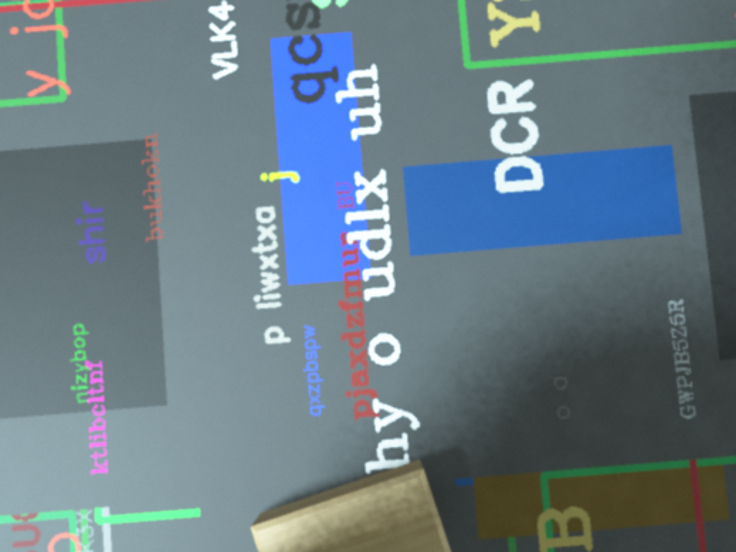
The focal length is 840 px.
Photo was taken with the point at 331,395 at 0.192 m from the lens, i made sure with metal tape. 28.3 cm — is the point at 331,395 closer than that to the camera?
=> yes
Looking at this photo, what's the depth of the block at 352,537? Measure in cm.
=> 17.3 cm
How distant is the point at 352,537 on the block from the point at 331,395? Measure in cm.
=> 3.3 cm
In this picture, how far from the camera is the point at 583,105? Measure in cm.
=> 19.7 cm
